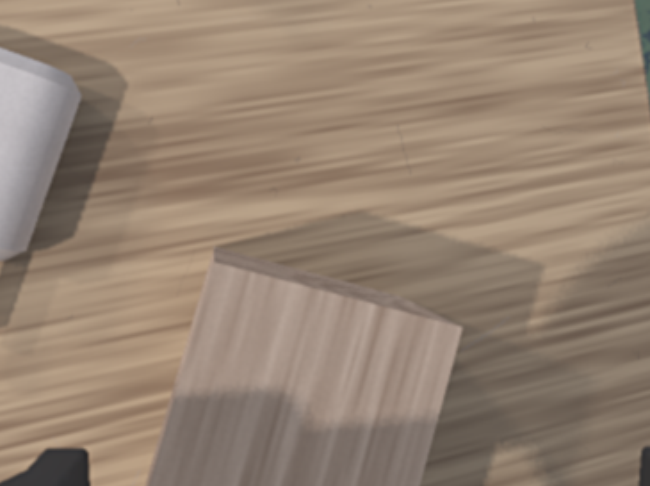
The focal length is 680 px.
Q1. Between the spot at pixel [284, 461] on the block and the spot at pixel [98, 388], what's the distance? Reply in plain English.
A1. 2.2 inches or so.

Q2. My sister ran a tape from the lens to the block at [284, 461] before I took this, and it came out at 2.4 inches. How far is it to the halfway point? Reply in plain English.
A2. That would be 1.2 inches.

